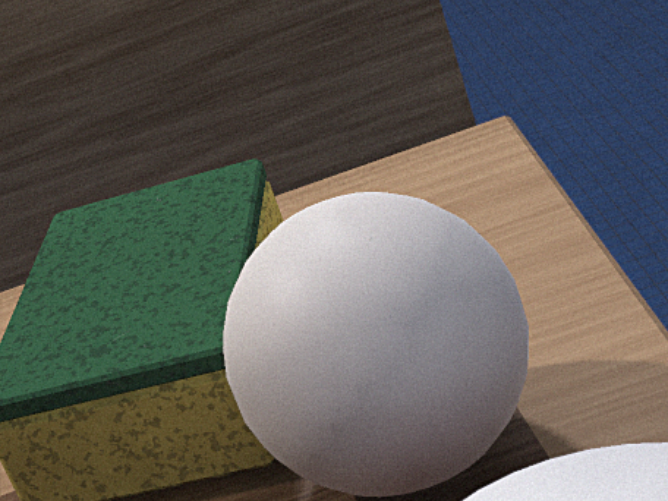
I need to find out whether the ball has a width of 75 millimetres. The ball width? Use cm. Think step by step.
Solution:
Depth ≈ 29.6 cm
Endpoints: (223, 344), (528, 344)
Size in pixels = 528 − 223 = 305 px
Focal length ≈ 1450 px
True size = depth × size in pixels / focal length = 29.6 × 305 / 1450 = 6.2 cm
